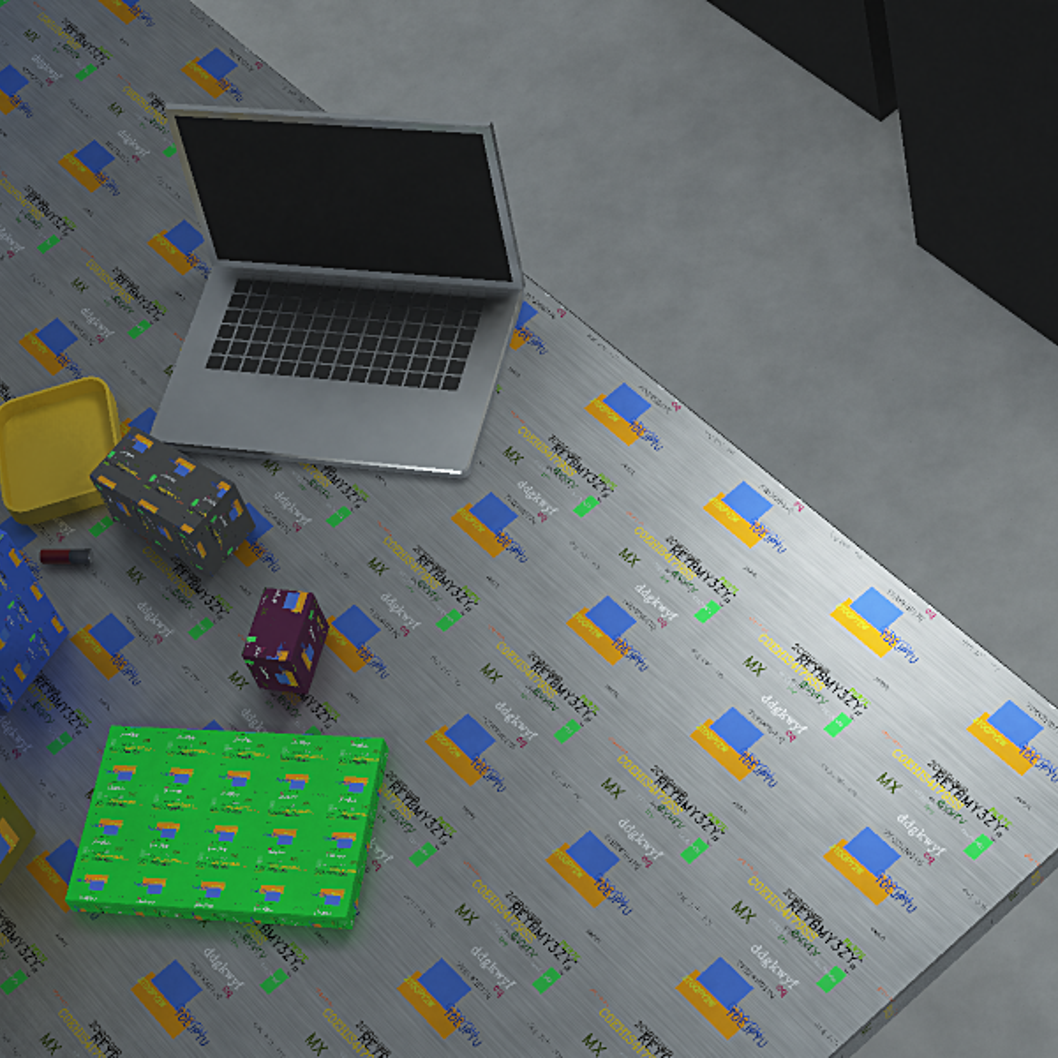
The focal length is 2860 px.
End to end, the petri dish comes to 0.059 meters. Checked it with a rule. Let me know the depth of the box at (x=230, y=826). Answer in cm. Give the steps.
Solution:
True span ≈ 26.4 cm
Edges: (87, 815), (370, 833)
Apparent span = sqrt((370 - 87)^2 + (833 - 815)^2) = 284 px
Depth = focal length * true span / apparent span = 2860 * 26.4 / 284 = 265.9 cm
